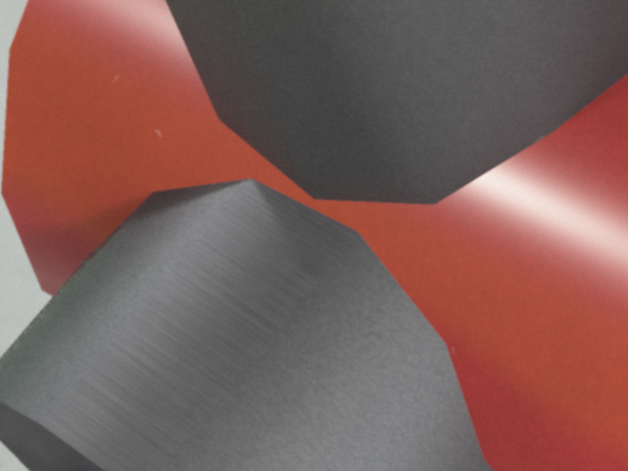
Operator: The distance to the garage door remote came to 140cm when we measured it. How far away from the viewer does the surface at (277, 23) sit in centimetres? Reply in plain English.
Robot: Estimated at 35cm.
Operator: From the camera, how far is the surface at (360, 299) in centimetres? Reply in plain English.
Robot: Depth: 36.8cm.
